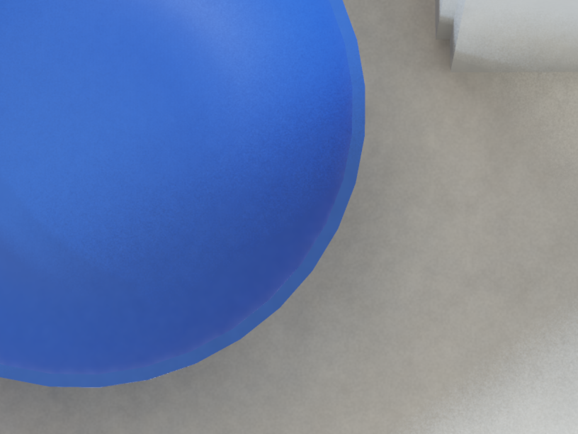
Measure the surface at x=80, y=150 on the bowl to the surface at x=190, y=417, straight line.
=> 7 cm
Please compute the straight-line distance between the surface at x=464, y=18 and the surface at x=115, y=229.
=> 10 cm
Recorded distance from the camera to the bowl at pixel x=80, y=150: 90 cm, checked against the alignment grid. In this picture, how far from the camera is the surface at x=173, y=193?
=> 90 cm
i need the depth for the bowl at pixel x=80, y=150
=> 90 cm
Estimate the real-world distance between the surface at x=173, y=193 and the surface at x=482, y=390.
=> 8 cm
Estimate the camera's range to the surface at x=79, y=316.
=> 89 cm
